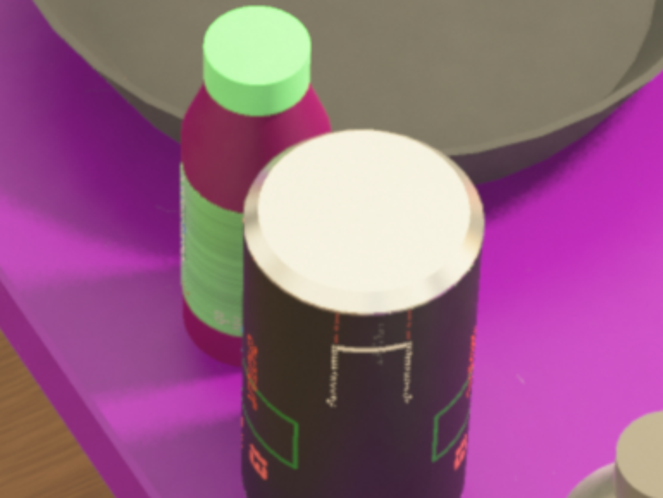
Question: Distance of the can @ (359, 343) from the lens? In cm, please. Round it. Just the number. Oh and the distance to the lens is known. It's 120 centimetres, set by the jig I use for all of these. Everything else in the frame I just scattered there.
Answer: 120

